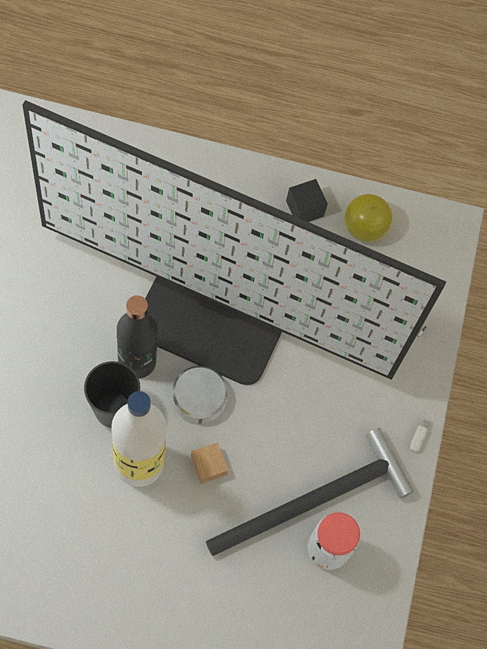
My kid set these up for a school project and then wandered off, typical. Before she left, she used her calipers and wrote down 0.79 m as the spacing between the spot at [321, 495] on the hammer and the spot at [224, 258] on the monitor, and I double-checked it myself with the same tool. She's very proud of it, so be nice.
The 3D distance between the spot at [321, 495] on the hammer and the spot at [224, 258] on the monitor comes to 0.79 m.
